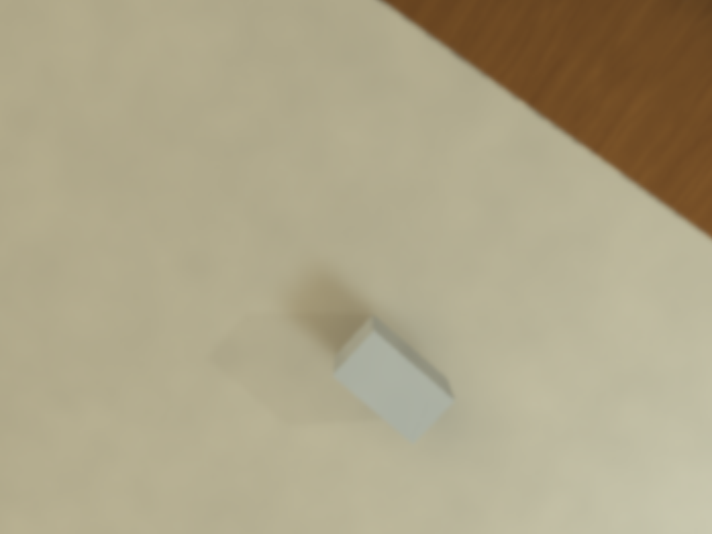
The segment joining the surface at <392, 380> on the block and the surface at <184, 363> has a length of 120 mm.
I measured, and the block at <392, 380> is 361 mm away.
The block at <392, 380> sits 361 mm from the camera.
